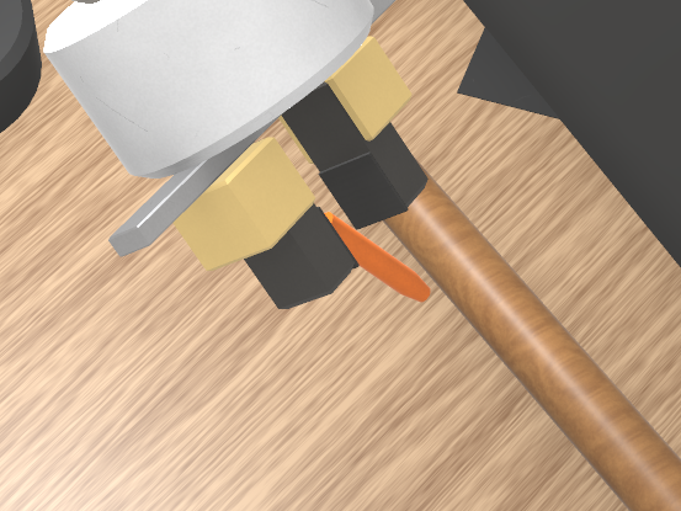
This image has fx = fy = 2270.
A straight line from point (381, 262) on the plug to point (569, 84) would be 275 millimetres long.
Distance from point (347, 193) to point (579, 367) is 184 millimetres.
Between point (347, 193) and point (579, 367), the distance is 184 millimetres.
